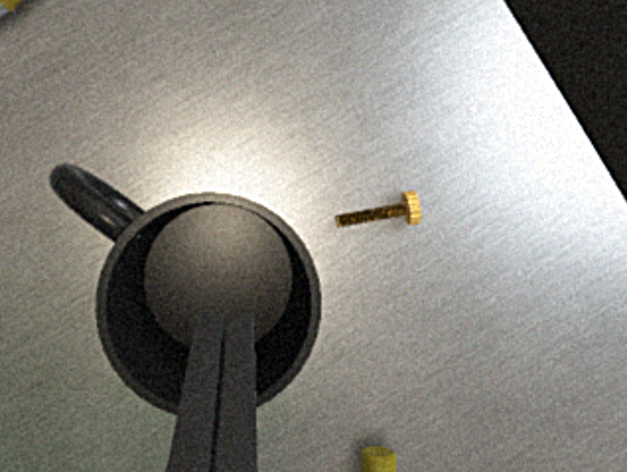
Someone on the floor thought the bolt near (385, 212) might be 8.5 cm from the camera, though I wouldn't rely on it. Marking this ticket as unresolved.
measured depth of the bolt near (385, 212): 28.7 cm
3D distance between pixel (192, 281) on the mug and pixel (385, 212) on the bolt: 8.6 cm
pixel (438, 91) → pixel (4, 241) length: 19.6 cm
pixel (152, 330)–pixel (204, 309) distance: 2.7 cm
